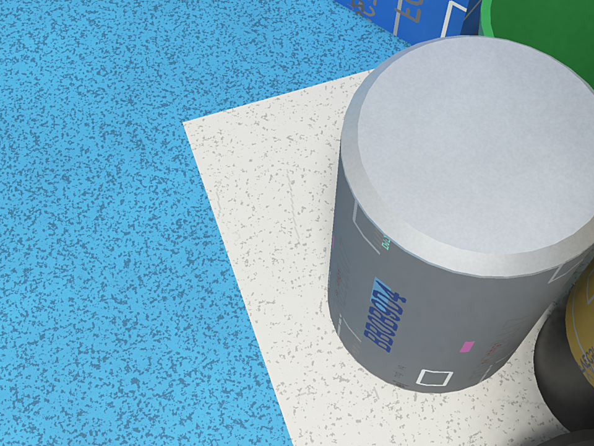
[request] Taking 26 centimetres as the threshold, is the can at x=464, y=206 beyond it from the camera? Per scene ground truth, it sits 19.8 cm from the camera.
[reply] no
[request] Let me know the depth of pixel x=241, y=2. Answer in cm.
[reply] about 37.4 centimetres
